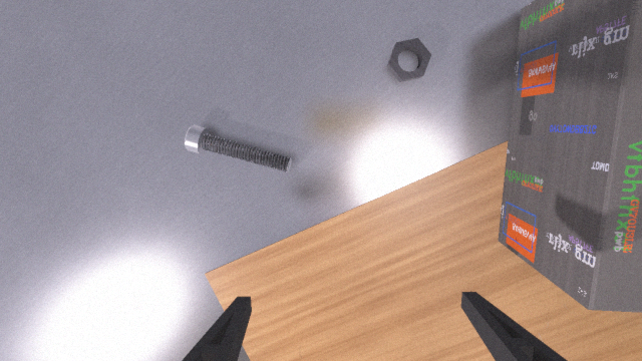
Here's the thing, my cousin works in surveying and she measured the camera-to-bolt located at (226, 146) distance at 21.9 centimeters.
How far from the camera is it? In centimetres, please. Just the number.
21.9
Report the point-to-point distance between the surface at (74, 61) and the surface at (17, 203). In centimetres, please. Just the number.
10.7
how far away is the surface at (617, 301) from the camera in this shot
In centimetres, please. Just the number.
14
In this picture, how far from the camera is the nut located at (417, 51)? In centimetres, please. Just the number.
20.7
